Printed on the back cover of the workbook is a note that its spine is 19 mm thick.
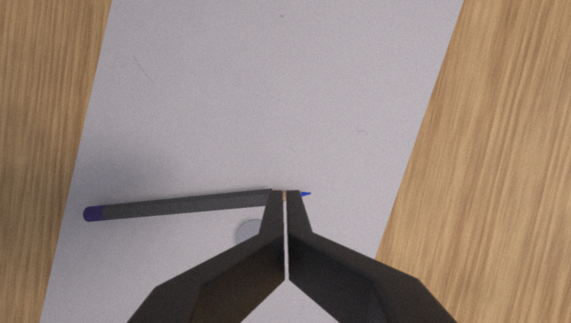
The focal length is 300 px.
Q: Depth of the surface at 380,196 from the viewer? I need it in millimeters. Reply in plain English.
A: Along the camera's viewing axis, the surface at 380,196 is 173 mm out.
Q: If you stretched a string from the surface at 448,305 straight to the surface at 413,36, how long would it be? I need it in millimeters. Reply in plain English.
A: In the real scene, the surface at 448,305 and the surface at 413,36 are separated by 151 mm, point to point.
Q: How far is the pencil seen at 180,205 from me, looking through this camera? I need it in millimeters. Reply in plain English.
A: The camera is separated from the pencil seen at 180,205 by 184 mm.
